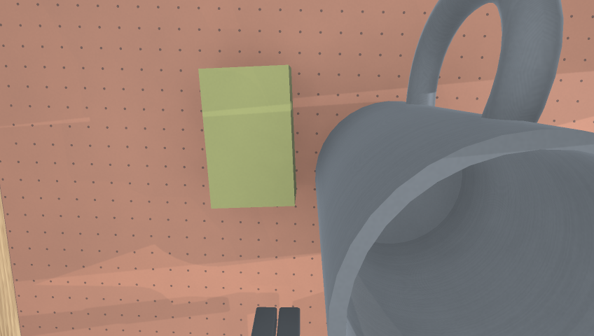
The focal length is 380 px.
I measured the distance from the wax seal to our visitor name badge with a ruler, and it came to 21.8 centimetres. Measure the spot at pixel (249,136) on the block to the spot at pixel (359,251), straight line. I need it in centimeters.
9.2
